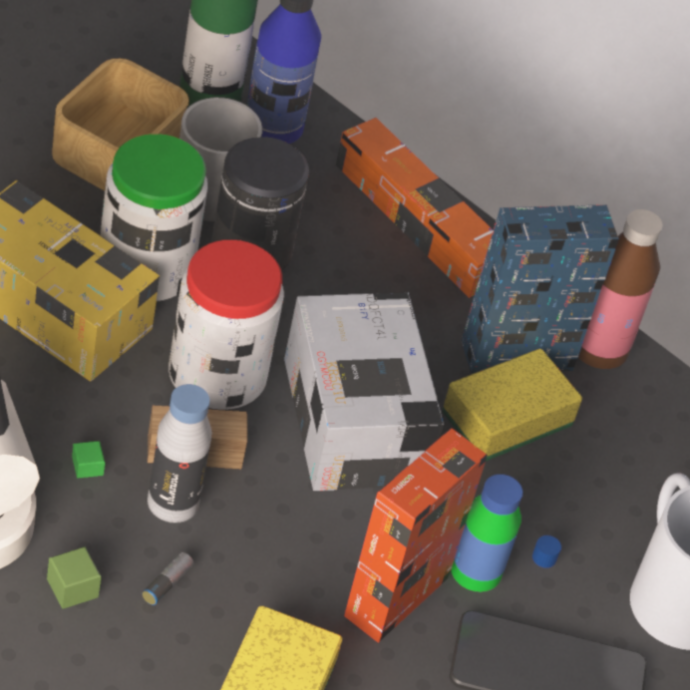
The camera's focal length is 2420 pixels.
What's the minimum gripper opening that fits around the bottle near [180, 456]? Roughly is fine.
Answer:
Approximately 4 cm.
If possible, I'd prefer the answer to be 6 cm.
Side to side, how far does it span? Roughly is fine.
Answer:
It's about 4 cm across.
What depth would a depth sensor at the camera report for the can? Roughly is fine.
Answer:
It's 207 cm away.
